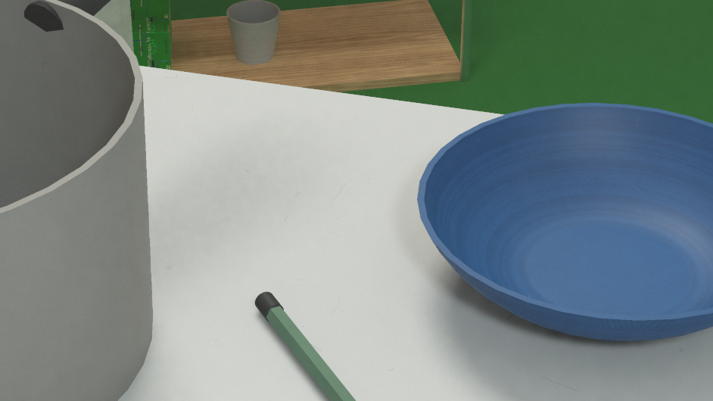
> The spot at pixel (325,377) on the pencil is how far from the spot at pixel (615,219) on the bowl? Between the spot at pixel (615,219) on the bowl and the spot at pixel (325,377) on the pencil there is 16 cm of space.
The straight-line distance between the spot at pixel (615,219) on the bowl and the spot at pixel (325,377) on the pencil is 16 cm.
